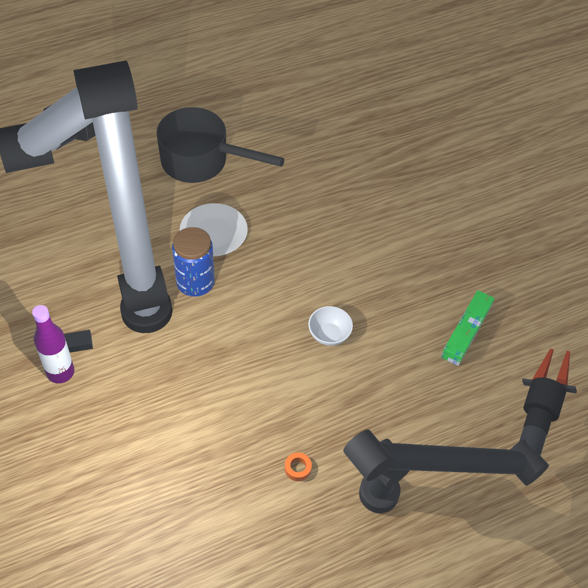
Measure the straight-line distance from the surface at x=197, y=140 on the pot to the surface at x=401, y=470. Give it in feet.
3.6ft
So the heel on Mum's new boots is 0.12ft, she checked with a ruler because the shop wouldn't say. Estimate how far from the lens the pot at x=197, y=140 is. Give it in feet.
7.8ft
